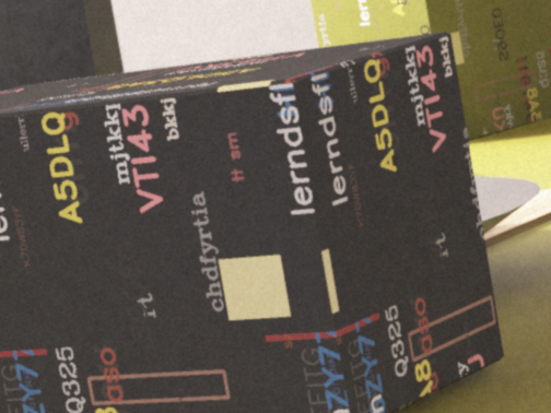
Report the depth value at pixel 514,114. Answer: 117.2 cm
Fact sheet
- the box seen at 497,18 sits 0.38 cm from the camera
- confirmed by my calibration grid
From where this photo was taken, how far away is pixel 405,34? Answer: 115.3 cm
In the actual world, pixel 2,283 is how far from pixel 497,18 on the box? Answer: 51.7 cm
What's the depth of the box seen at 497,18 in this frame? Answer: About 116.7 cm, going by the photo. Is 0.38 cm a typo?
